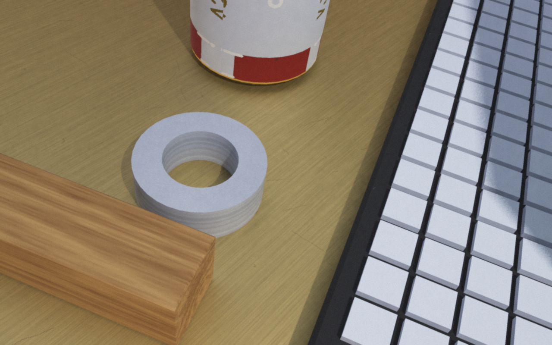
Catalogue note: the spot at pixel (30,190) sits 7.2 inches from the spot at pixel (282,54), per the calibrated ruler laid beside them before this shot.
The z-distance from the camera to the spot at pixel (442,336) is 9.3 inches.
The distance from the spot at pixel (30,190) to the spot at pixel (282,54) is 7.2 inches.
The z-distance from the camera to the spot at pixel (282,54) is 13.7 inches.
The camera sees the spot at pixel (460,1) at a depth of 17.4 inches.
